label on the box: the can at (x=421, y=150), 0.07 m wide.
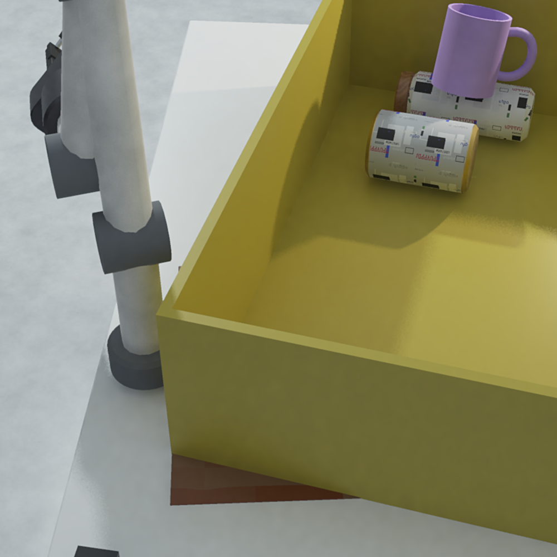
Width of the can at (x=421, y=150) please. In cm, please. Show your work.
Actual span = 7.0 cm (from the question)
There's nothing to calculate: the width is 7.0 cm.
